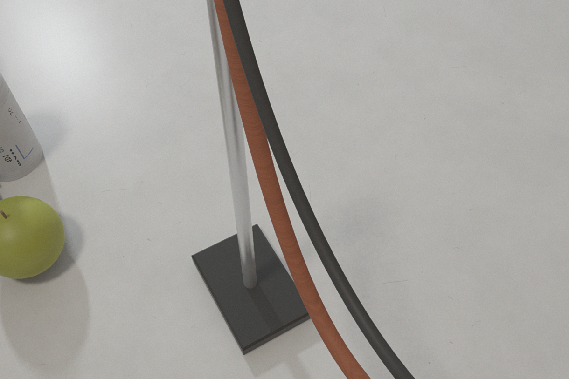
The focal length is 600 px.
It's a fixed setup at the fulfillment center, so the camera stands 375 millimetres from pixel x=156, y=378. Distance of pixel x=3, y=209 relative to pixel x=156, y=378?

147 millimetres

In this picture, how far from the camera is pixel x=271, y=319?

385 millimetres

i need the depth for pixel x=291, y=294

395 millimetres

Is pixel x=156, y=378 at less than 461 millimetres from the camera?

yes

